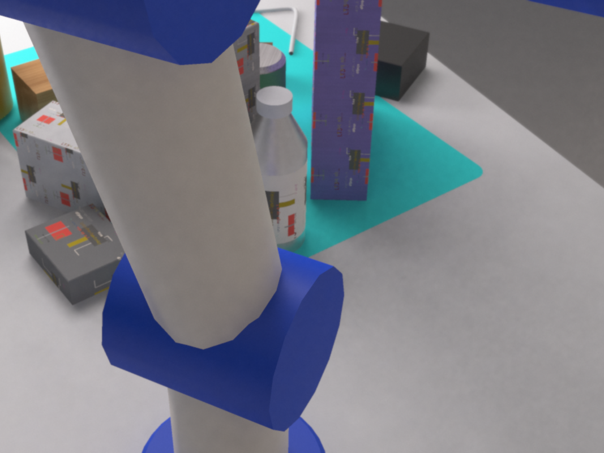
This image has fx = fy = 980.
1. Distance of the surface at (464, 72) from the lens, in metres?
2.704
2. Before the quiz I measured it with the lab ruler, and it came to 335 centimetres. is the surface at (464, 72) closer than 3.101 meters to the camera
no
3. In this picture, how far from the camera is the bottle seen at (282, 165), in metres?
1.016
